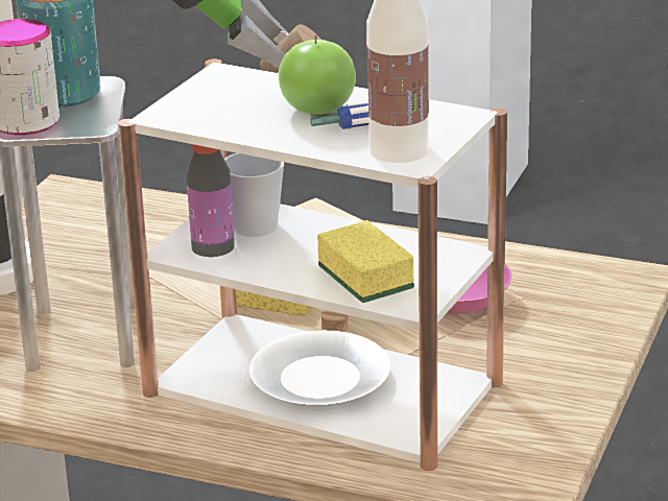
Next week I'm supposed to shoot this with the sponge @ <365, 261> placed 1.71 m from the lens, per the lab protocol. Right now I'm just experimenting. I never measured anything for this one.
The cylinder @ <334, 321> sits 2.22 m from the camera.
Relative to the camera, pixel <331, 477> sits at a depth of 1.97 m.
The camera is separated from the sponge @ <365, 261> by 1.94 m.
